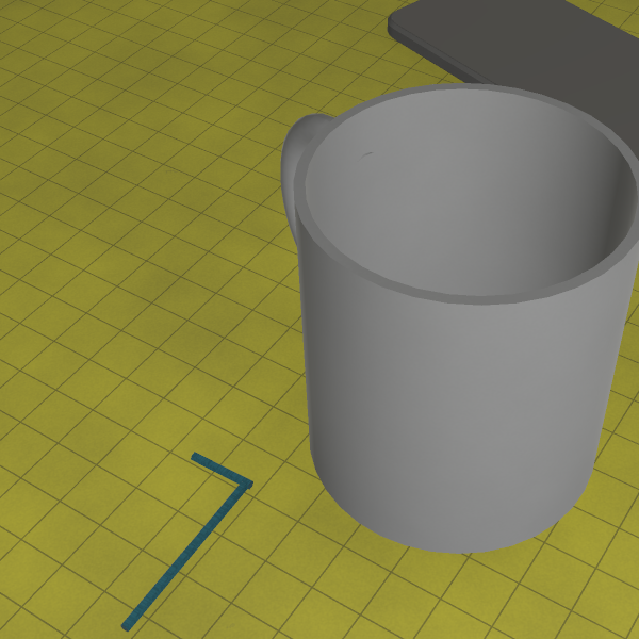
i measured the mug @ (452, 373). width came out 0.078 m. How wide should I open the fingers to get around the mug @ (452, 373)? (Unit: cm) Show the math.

True size ≈ 7.8 cm (as stated)
Answer: 7.8 cm
